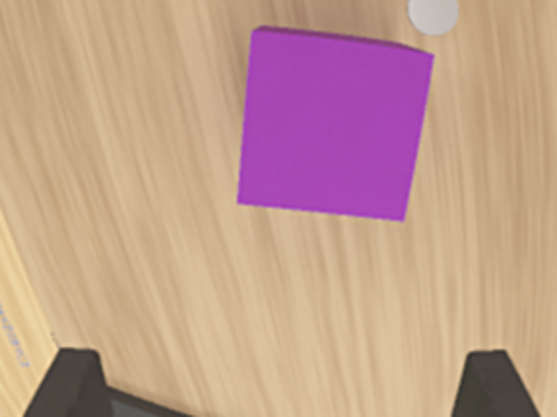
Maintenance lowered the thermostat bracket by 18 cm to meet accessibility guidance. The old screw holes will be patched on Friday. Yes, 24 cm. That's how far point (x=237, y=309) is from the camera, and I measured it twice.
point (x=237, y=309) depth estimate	24 cm
